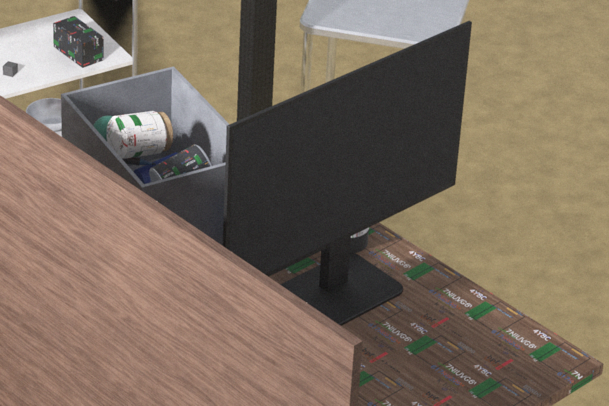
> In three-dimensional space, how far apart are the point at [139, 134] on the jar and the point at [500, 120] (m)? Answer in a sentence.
The vector from the point at [139, 134] on the jar to the point at [500, 120] has a length of 2.45 m.
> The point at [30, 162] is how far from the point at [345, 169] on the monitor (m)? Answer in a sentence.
The segment joining the point at [345, 169] on the monitor and the point at [30, 162] has a length of 0.6 m.
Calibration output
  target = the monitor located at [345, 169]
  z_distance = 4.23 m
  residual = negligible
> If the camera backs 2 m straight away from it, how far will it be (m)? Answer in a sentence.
That would be 6.23 m.
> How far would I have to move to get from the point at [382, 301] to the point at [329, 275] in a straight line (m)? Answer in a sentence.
The straight-line distance between the point at [382, 301] and the point at [329, 275] is 0.12 m.
